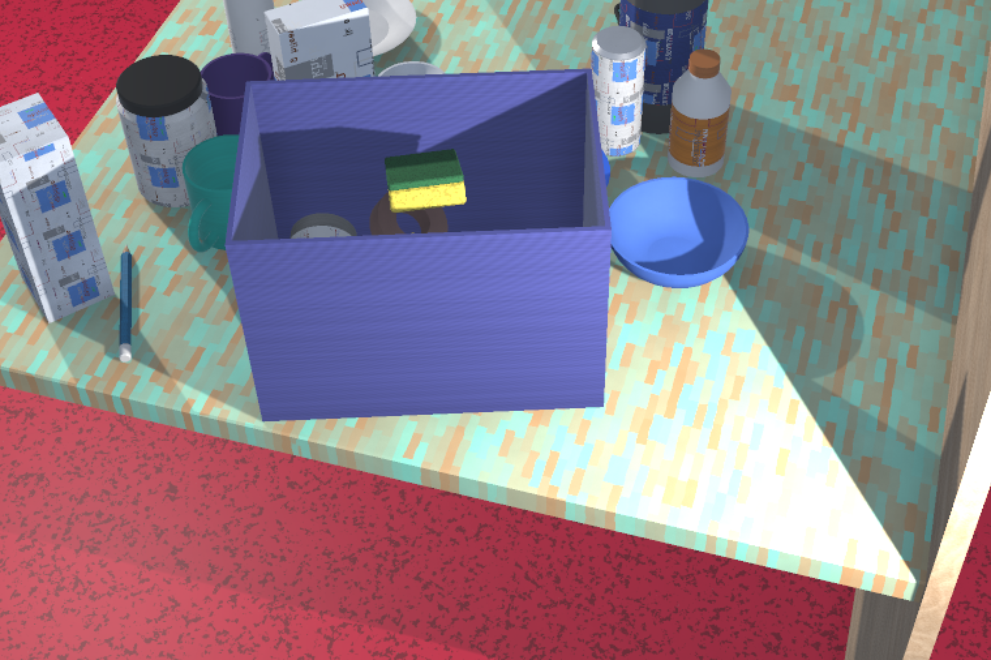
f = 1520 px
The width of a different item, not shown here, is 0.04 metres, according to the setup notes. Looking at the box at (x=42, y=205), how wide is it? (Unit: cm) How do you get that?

Depth ≈ 133.8 cm
Edges: (3, 222), (84, 193)
Size in the image = sqrt((84 - 3)^2 + (222 - 193)^2) = 86 px
Real size = depth * size in the image / focal length = 133.8 * 86 / 1520 = 7.6 cm
